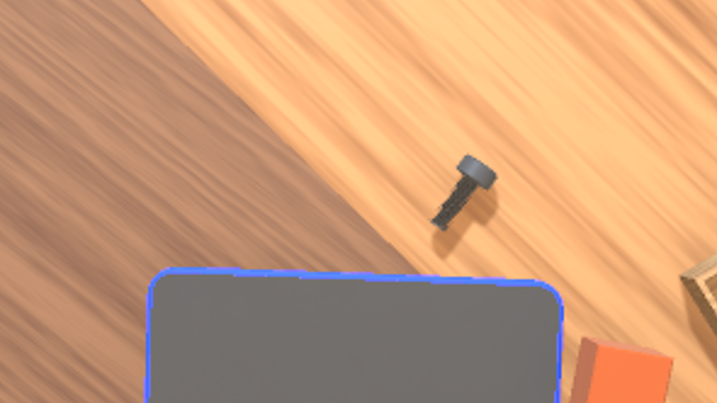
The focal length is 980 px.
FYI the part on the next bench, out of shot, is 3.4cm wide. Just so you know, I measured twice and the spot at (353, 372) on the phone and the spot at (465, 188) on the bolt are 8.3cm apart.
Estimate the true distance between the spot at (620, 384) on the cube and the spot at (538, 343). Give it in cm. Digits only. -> 3.5
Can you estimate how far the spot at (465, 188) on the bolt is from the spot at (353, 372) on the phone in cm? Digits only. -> 8.3
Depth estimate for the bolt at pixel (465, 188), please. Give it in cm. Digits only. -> 37.6
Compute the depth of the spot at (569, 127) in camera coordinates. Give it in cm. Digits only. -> 38.7
